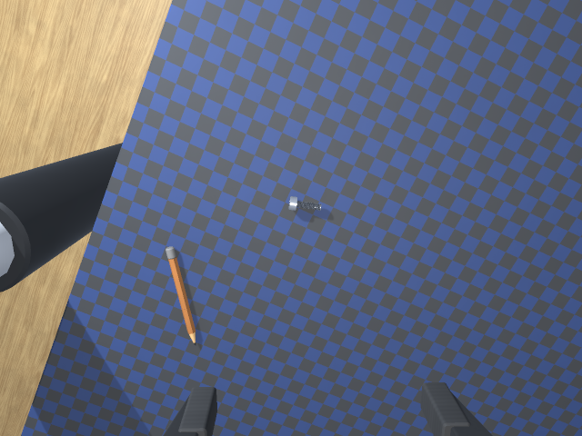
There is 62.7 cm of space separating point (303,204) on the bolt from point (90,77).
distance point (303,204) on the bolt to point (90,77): 62.7 cm.
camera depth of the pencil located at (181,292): 31 cm.
